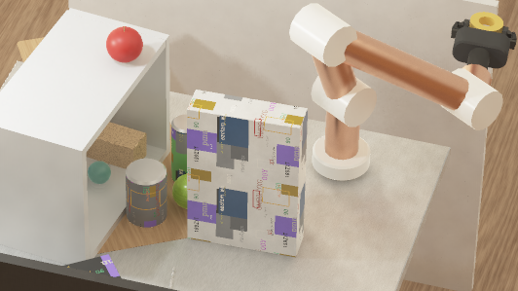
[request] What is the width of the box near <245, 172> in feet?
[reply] 0.7 feet.
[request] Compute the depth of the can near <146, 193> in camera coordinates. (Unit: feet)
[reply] 15.9 feet.
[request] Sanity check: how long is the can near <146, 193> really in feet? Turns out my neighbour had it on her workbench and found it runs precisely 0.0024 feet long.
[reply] 0.0024 feet can't be right. It looks like about 0.4 feet.
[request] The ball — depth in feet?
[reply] 16.2 feet.
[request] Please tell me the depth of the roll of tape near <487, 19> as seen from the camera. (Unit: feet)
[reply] 17.1 feet.
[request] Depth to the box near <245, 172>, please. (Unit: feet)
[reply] 15.6 feet.
